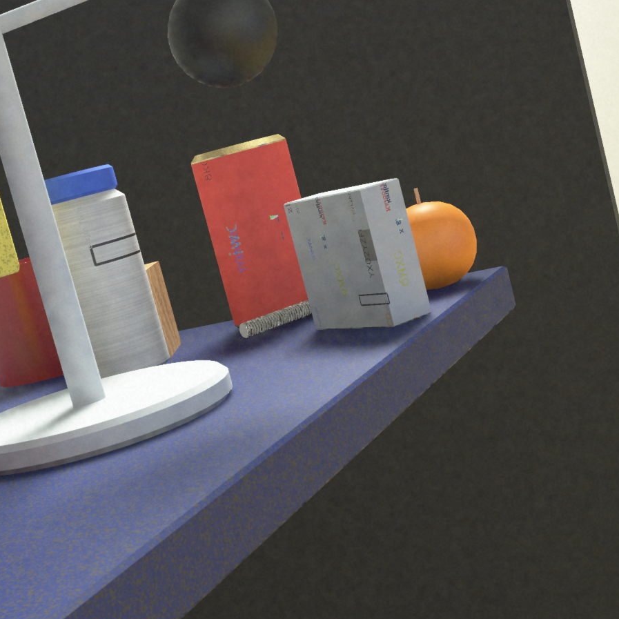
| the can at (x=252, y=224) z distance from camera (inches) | 32.1 |
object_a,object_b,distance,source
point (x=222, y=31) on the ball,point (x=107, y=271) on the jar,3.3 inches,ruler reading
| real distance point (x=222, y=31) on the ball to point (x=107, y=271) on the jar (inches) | 3.3 |
